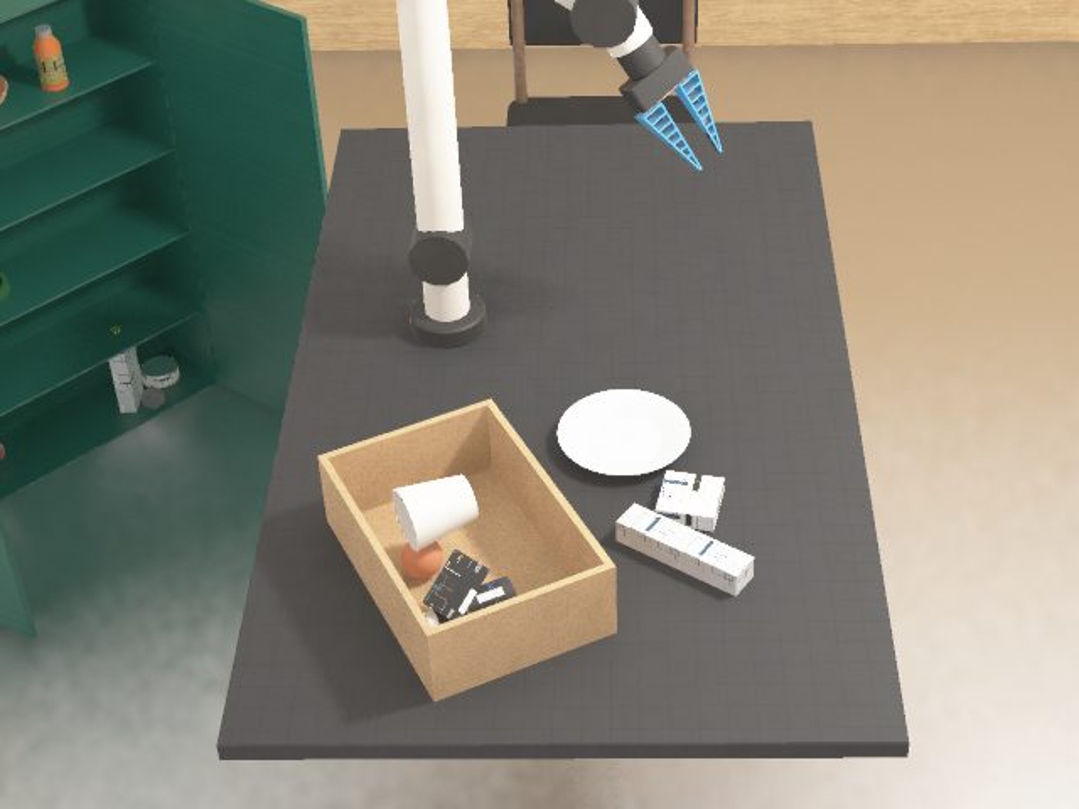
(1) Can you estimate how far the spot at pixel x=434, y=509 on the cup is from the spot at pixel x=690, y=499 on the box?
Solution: 0.38m
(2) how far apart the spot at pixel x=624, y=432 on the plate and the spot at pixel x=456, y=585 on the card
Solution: 0.44m
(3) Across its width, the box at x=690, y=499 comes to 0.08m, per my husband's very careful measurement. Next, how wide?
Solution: 0.08m
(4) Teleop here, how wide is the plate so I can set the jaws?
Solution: 0.18m
